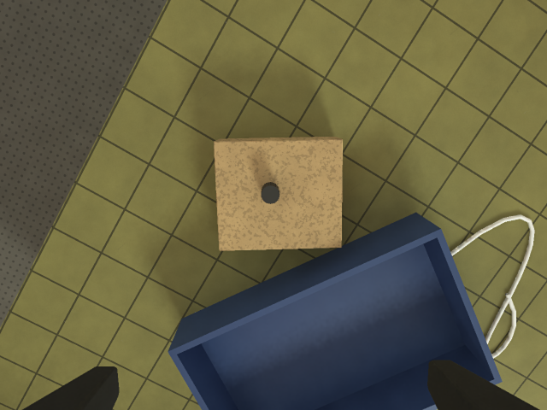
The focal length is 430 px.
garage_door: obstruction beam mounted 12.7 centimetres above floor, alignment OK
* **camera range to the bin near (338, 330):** 49.2 centimetres
